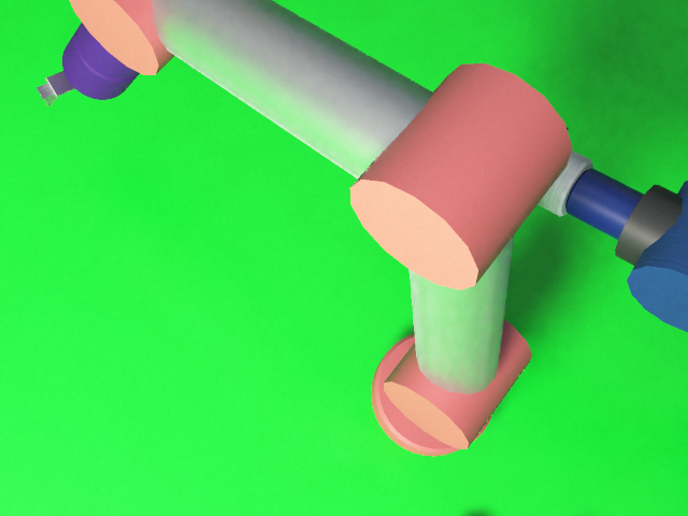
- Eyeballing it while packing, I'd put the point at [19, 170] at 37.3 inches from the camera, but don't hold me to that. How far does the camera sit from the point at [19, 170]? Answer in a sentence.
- That's 43.1 inches.
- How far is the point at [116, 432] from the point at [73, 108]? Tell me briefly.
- roughly 15.5 inches
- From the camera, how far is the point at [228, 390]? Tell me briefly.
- Roughly 41.1 inches from the viewpoint.
